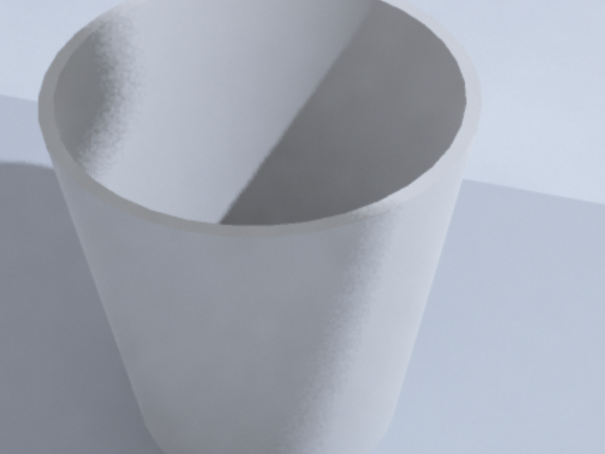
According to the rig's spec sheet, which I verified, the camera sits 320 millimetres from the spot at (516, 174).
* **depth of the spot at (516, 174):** 320 millimetres
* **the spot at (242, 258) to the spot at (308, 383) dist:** 35 millimetres
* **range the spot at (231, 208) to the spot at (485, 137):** 81 millimetres
